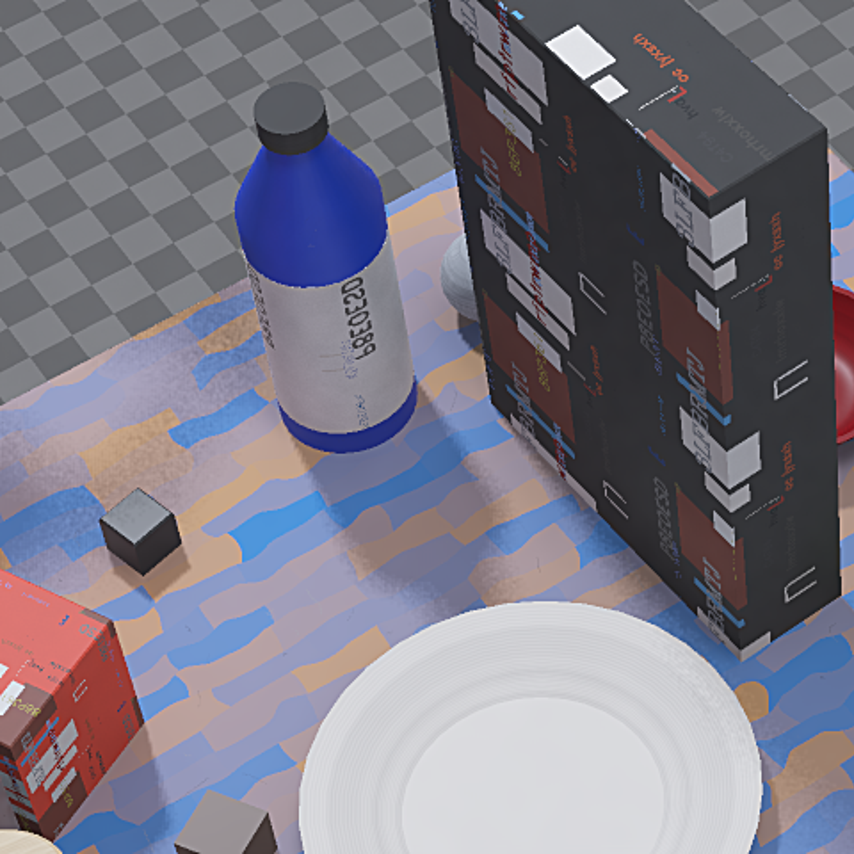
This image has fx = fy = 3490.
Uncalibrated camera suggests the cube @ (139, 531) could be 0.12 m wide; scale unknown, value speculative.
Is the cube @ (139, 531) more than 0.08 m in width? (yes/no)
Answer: no
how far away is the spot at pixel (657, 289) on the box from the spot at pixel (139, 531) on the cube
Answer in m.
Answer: Approximately 0.31 m.
